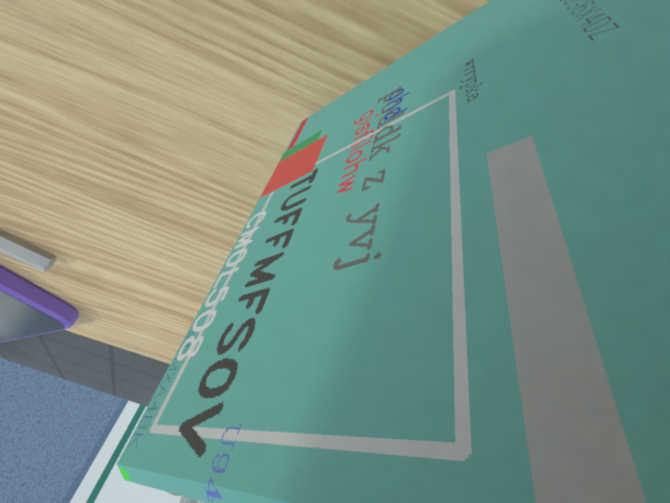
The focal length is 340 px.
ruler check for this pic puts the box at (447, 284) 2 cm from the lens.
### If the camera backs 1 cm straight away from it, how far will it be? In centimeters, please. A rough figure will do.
3 cm

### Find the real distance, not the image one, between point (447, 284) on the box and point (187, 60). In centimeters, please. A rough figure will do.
6 cm

